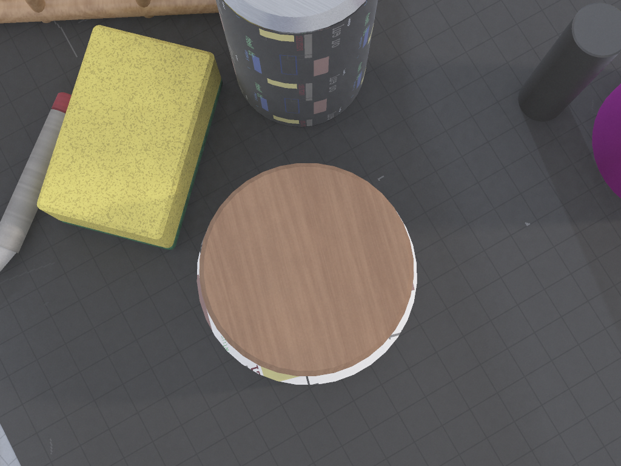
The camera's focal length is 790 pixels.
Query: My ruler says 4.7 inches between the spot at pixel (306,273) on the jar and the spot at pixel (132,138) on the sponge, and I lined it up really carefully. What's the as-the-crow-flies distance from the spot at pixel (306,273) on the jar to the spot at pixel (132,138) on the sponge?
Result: 4.7 inches
